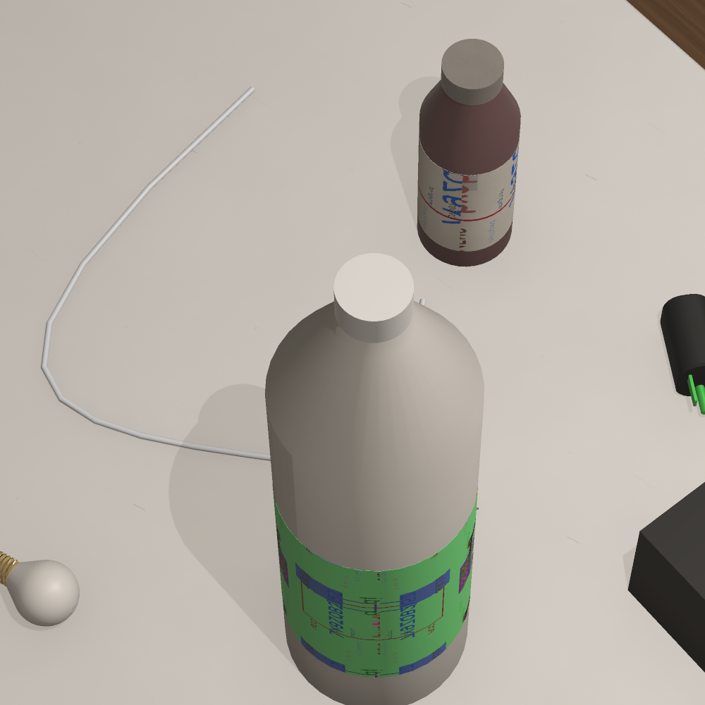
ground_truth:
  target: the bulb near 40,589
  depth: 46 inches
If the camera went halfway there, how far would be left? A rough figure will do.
23 inches
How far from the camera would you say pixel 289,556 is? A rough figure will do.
42 inches
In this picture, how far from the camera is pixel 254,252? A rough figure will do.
51 inches
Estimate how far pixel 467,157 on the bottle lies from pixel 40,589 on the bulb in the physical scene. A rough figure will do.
11 inches
